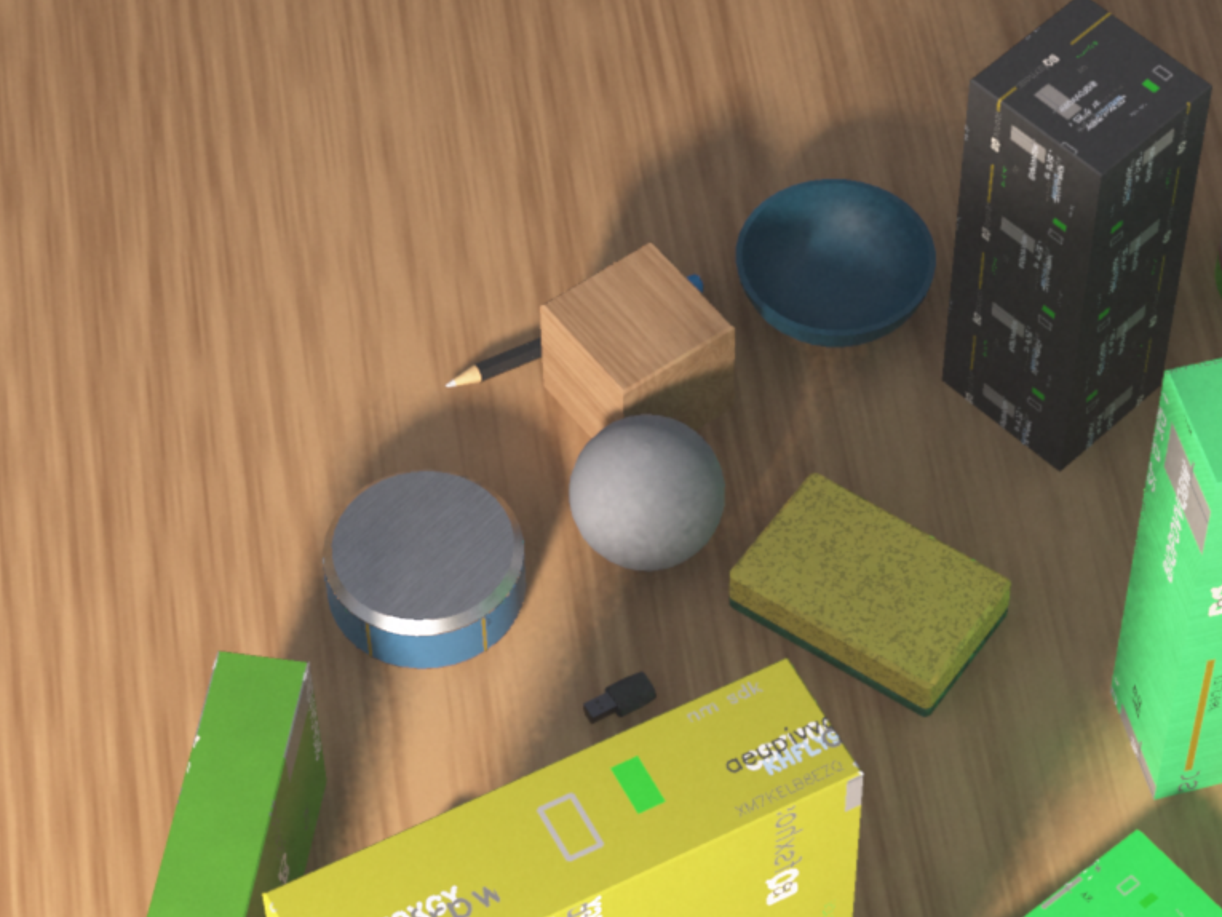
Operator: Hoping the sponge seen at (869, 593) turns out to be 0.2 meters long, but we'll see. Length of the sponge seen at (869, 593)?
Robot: 0.11 meters.
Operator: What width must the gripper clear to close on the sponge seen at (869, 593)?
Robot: 0.07 meters.
